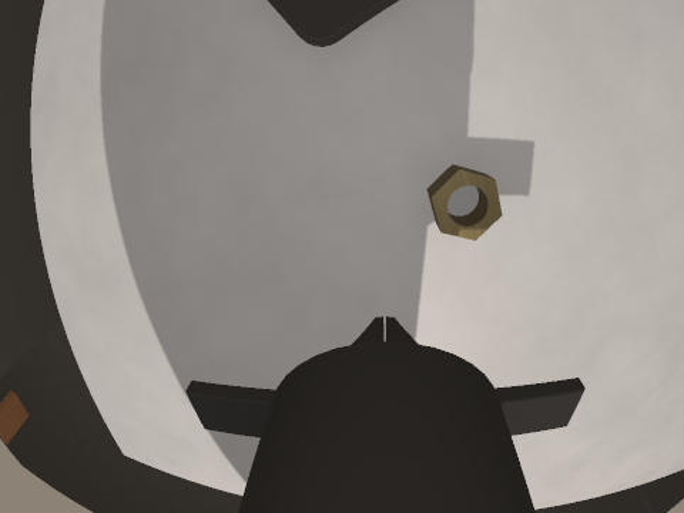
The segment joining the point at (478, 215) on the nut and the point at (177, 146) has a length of 134 mm.
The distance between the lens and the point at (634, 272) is 137 mm.
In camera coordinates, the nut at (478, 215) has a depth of 128 mm.
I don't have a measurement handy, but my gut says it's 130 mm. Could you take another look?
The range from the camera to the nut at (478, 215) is 128 mm.
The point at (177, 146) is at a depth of 136 mm.
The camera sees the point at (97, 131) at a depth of 136 mm.
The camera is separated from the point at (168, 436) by 231 mm.
